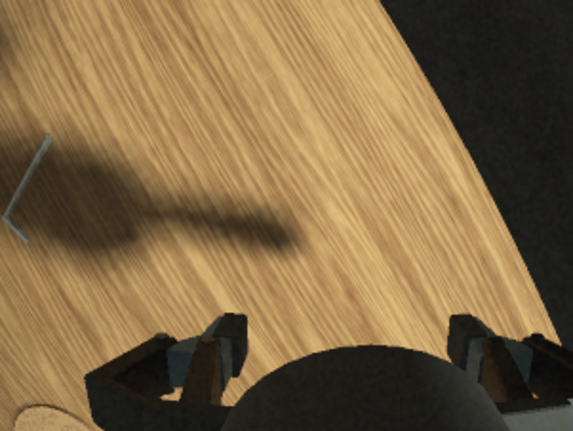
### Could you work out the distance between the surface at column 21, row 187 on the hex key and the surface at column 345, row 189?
Around 19.5 centimetres.

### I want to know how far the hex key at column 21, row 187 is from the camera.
Its depth is about 25.7 centimetres.

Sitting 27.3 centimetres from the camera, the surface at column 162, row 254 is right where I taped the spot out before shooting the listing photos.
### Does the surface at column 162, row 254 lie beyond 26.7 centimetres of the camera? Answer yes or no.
yes

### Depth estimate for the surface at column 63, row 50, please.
It's 25.6 centimetres away.

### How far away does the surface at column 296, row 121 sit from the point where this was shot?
The depth is 25.3 centimetres.

